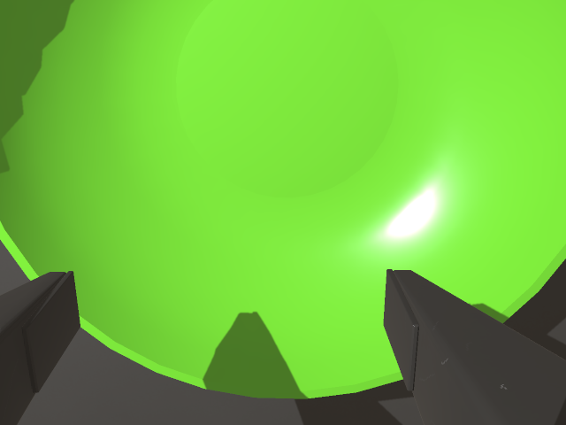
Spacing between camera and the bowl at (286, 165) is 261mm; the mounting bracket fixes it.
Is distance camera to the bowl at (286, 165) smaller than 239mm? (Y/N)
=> N
